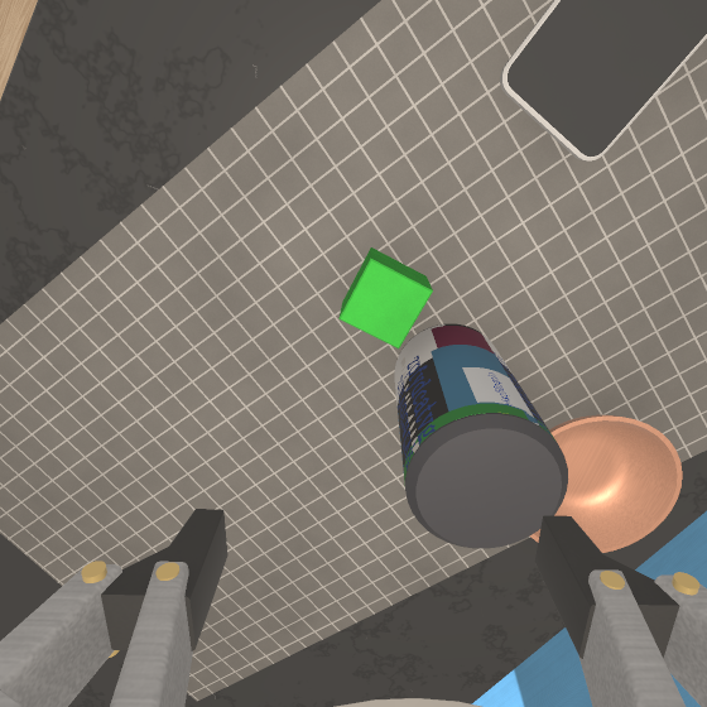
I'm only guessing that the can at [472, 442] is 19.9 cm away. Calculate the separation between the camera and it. 19.2 cm
